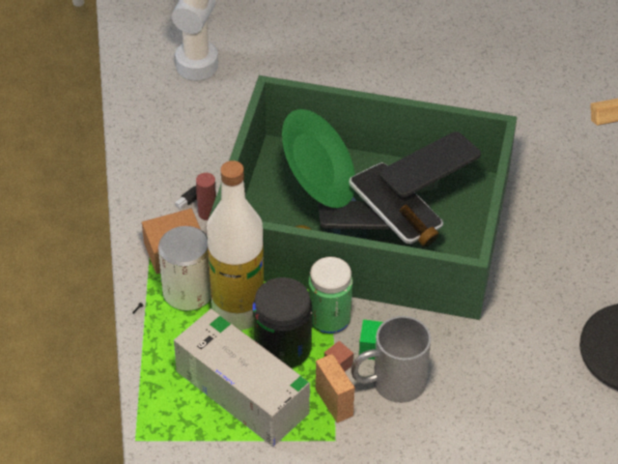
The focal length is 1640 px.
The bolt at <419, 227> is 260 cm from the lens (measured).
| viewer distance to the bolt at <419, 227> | 260 cm |
